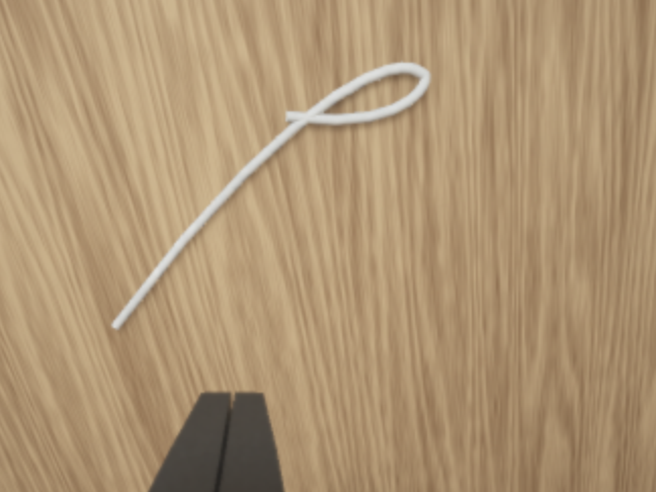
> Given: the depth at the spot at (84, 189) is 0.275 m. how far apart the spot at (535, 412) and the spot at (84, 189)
roughly 0.284 m
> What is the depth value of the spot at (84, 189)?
0.275 m
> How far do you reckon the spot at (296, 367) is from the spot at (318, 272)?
roughly 0.058 m
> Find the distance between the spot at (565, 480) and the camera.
roughly 0.363 m
